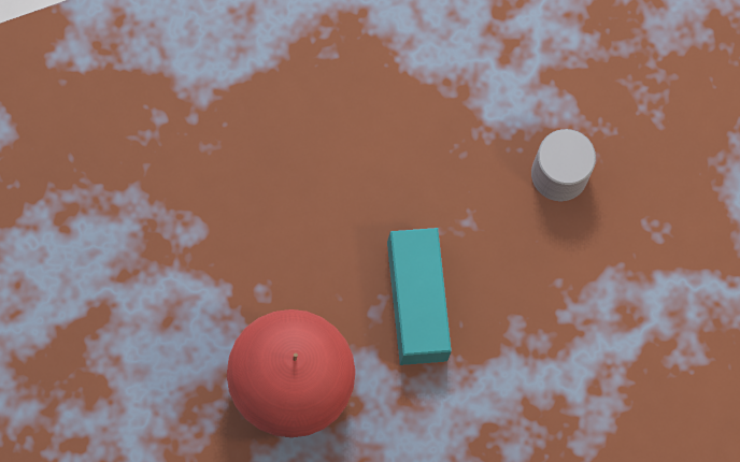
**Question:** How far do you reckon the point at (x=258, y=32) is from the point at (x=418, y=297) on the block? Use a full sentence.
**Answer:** The straight-line distance between the point at (x=418, y=297) on the block and the point at (x=258, y=32) is 0.21 metres.

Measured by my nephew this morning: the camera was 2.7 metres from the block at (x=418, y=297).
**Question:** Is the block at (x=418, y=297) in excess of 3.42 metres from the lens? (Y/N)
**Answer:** N.

